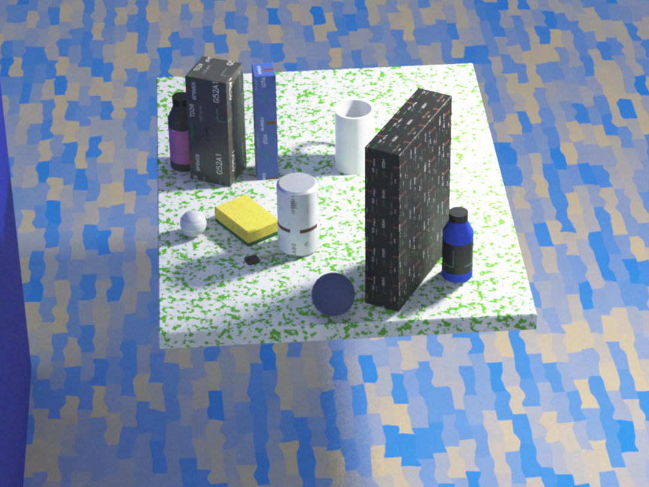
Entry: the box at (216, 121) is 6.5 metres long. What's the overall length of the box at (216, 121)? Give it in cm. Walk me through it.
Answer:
6.5 metres can't be right, so I'll go by the picture.
Distance from the camera ≈ 362.6 cm
Opposite edges: (213, 58), (218, 184)
Size in pixels = sqrt((218 - 213)^2 + (184 - 58)^2) = 126 px
Focal length ≈ 2180 px
Actual size = distance from the camera * size in pixels / focal length = 362.6 * 126 / 2180 = 21.0 cm
